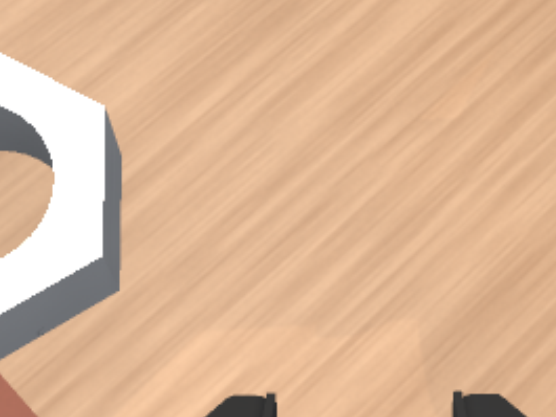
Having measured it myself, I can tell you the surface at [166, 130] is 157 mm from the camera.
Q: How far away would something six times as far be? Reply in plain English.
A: It works out to 942 mm.
